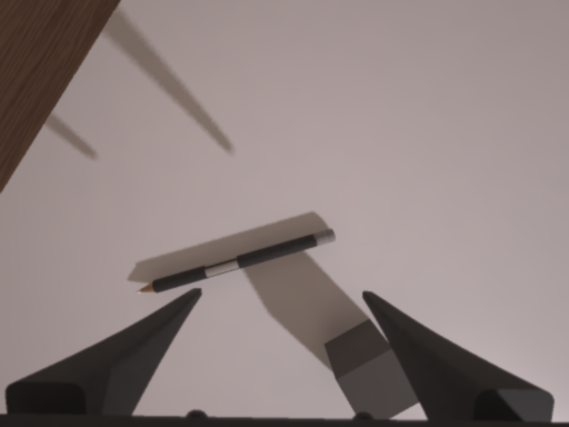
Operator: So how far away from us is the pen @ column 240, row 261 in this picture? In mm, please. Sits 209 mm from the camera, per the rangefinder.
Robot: 209
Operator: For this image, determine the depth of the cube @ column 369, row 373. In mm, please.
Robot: 184
